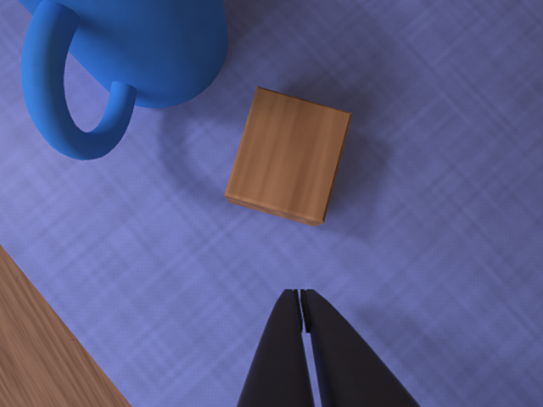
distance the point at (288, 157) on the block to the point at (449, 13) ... 12.1 cm
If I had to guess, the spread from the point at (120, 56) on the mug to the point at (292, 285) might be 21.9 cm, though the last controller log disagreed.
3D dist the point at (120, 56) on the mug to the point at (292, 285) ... 11.4 cm
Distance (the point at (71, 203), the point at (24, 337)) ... 6.2 cm
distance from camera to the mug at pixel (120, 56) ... 12.2 cm
